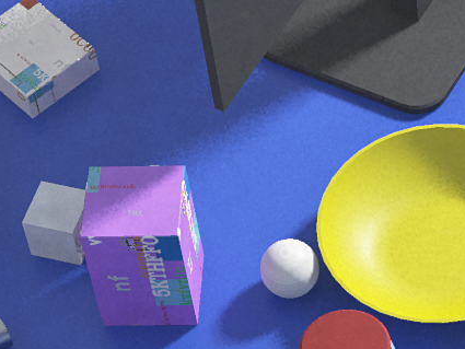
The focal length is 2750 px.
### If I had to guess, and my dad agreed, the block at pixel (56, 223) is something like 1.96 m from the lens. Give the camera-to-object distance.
2.09 m

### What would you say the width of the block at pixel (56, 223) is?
0.04 m

